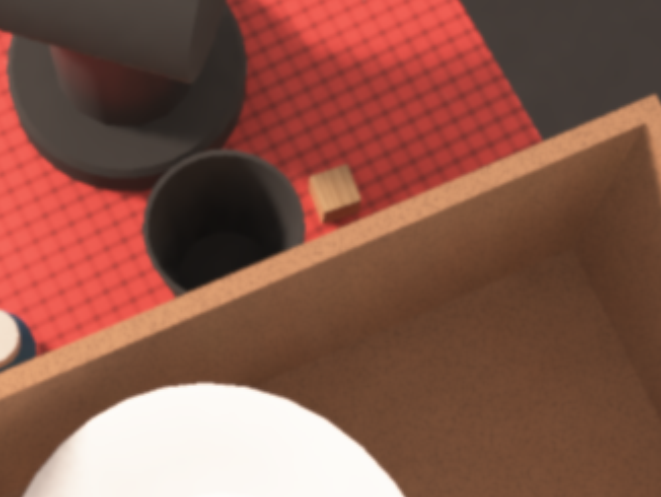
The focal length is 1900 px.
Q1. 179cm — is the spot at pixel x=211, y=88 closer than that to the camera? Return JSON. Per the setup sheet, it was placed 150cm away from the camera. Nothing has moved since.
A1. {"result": true}

